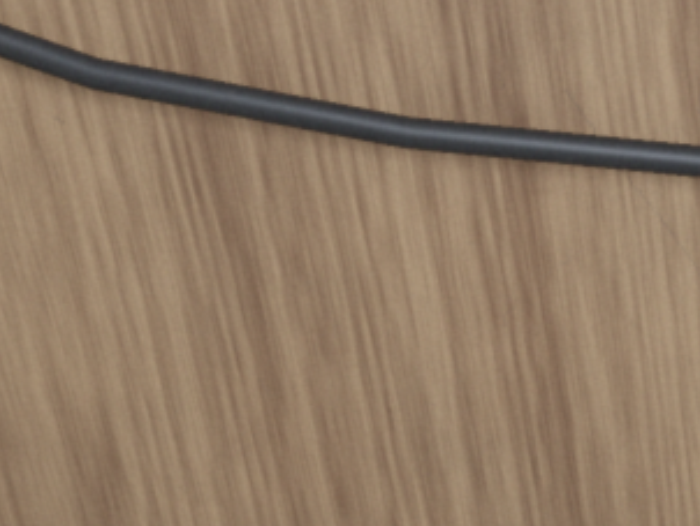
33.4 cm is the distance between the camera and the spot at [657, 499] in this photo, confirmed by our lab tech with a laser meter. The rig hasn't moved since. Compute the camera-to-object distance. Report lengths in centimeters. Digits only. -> 33.4
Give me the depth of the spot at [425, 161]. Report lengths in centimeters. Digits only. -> 30.4
